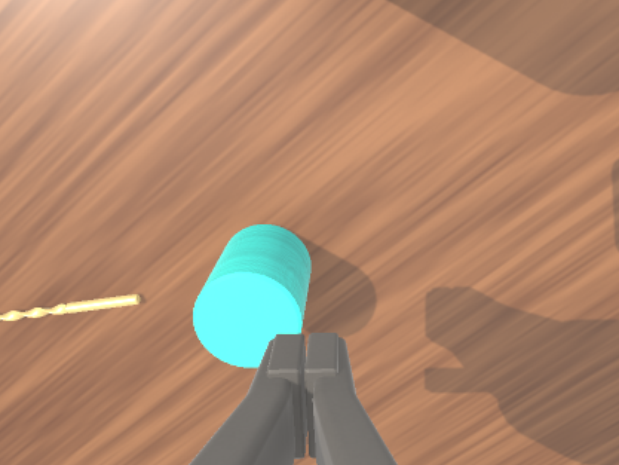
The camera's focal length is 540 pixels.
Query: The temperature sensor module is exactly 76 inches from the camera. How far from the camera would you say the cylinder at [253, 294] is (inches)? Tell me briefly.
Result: The camera is 6.1 inches from the cylinder at [253, 294].
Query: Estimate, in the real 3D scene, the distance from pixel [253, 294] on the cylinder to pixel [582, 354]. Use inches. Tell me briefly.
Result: approx 5.1 inches
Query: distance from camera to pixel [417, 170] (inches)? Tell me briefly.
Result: Maybe 7.1 inches.
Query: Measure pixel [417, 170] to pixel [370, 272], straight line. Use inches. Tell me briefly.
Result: Somewhere around 1.6 inches.
